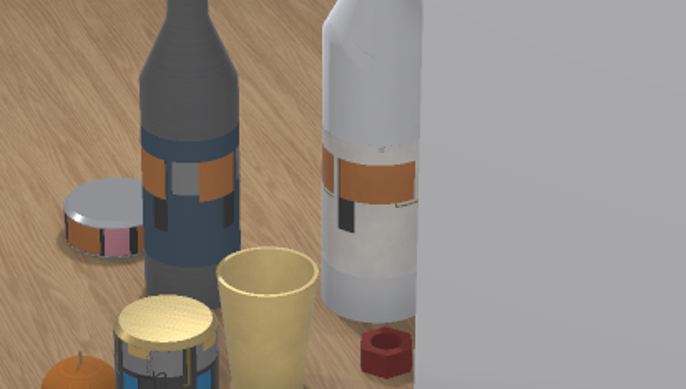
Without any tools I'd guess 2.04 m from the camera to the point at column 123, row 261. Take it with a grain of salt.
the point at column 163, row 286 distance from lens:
2.22 m
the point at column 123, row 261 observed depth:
2.29 m
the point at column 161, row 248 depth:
2.2 m
